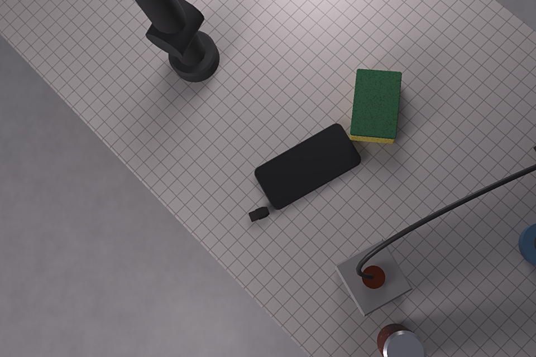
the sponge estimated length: 11 cm
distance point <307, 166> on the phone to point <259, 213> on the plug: 11 cm
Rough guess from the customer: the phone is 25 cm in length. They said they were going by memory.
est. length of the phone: 16 cm
